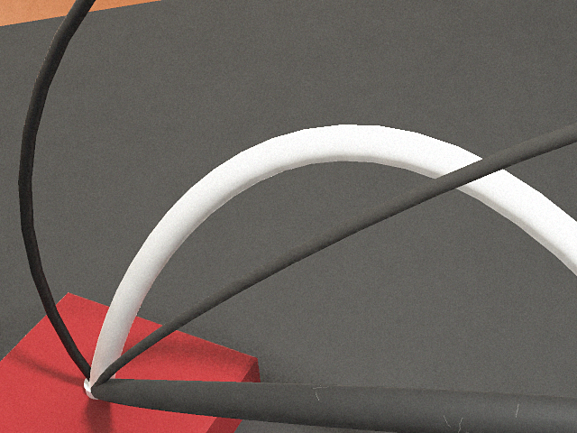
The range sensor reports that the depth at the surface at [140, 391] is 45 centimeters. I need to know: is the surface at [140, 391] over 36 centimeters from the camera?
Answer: Yes.
